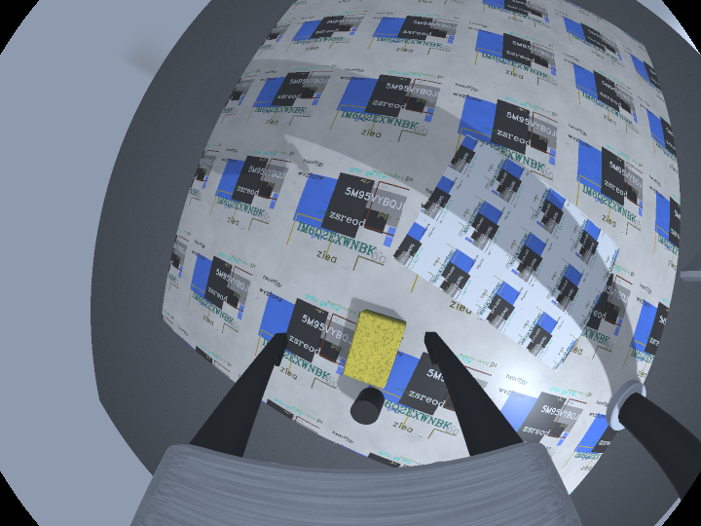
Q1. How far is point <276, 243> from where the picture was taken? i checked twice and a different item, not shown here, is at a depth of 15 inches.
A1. roughly 15.1 inches

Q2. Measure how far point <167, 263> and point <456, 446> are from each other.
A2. roughly 88.1 inches

